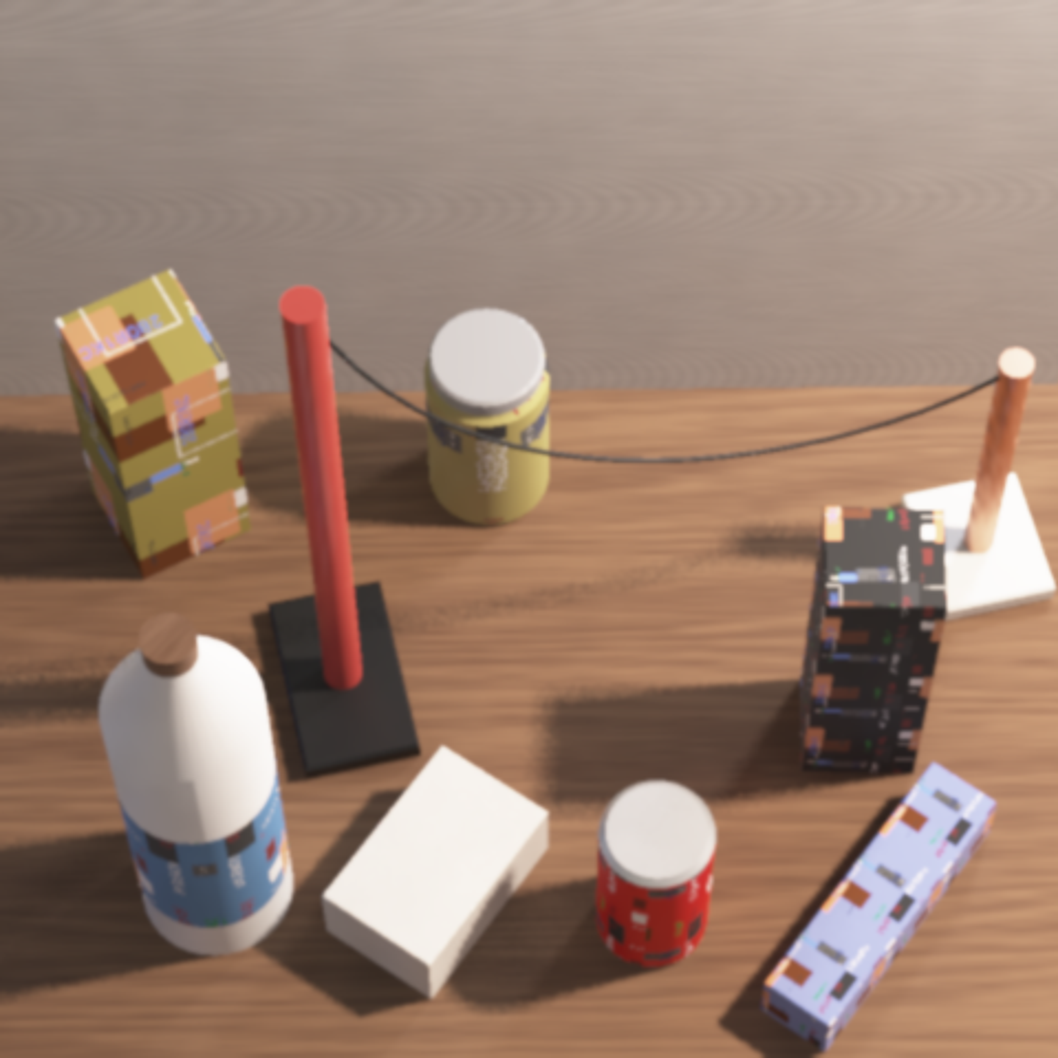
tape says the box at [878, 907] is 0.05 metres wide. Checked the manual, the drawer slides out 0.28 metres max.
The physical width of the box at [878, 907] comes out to 0.05 metres.
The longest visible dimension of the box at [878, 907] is 0.18 metres.
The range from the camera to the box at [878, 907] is 2 metres.
